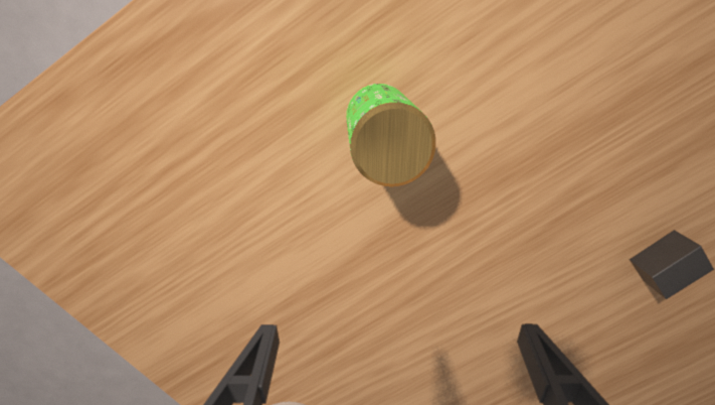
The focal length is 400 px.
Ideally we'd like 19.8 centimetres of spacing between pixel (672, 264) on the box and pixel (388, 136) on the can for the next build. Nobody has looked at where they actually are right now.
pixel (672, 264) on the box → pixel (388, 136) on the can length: 39.3 centimetres
